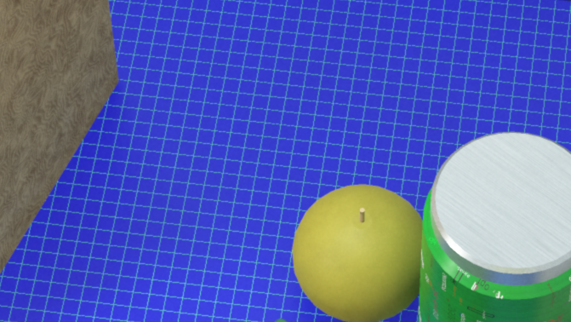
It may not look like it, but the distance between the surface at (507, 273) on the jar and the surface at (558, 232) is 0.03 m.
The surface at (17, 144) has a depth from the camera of 1.26 m.
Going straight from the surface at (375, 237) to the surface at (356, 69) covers 0.15 m.
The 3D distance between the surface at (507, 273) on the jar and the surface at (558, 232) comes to 0.03 m.
